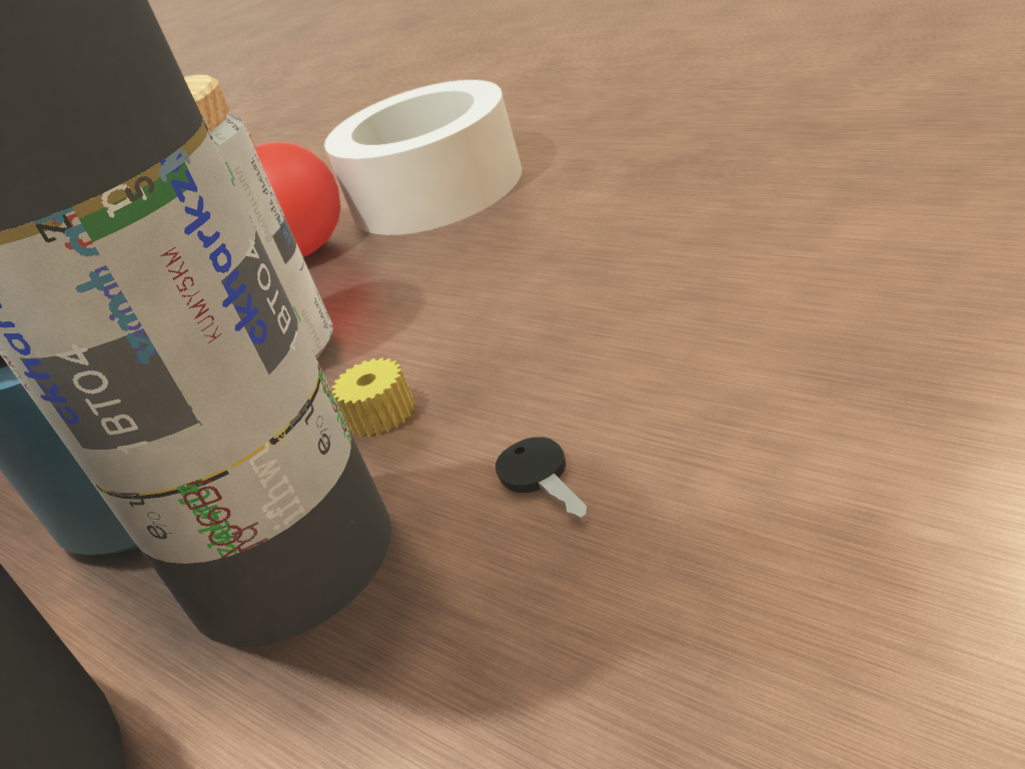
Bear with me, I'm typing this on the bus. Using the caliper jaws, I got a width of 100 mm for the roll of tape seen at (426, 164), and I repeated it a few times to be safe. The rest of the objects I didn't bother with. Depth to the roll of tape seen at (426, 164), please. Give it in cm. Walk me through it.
Real span ~ 10.0 cm, as given
Opposite edges: (341, 187), (511, 130)
Span in pixels = sqrt((511 - 341)**2 + (187 - 130)**2) = 179 px
Focal length ~ 900 px
Distance from the camera = focal length * real span / span in pixels = 900 * 10.0 / 179 = 50.3 cm
